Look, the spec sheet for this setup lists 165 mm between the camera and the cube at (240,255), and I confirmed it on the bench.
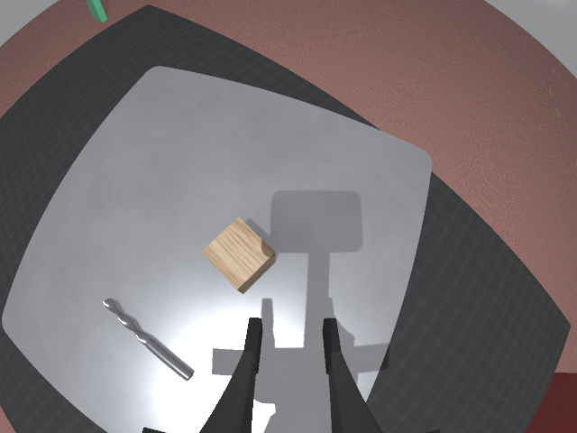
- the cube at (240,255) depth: 165 mm.
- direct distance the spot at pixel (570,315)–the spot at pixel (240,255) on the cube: 1730 mm.
